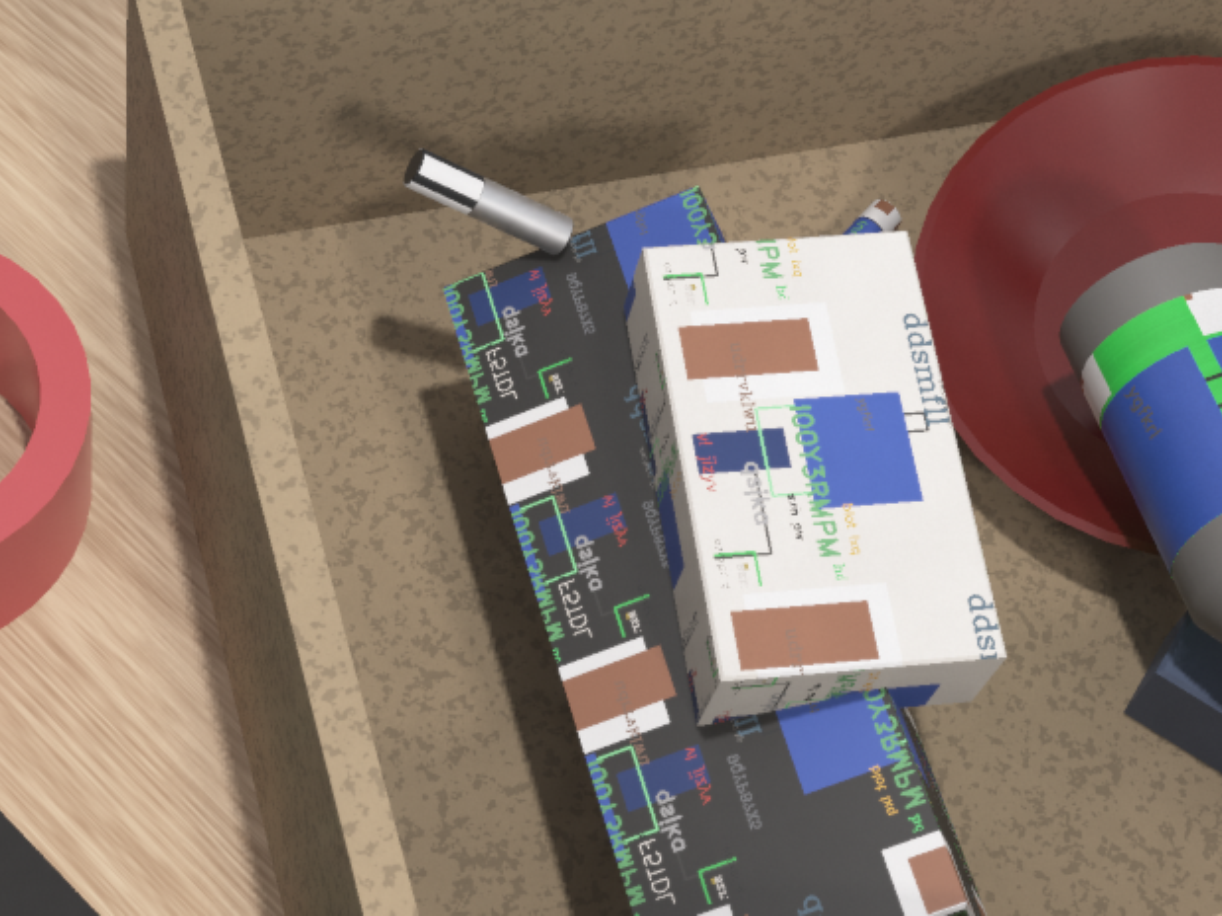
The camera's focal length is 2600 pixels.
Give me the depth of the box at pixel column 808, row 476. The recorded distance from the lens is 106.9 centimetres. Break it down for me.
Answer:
Depth = 106.9 cm (given)
No estimate is needed, so the answer is 106.9 cm.
